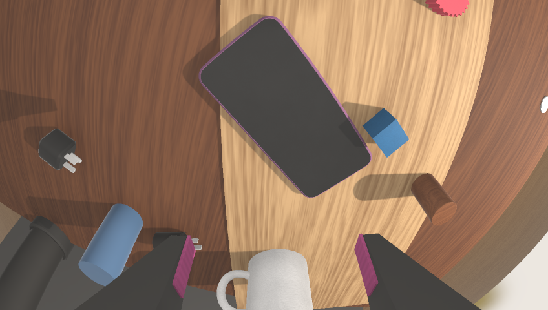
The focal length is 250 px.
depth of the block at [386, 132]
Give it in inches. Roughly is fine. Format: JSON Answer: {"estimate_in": 7}
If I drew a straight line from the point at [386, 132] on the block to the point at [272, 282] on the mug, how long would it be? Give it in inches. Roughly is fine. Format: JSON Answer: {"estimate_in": 8}
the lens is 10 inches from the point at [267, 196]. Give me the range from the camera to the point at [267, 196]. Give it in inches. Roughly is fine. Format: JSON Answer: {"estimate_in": 10}
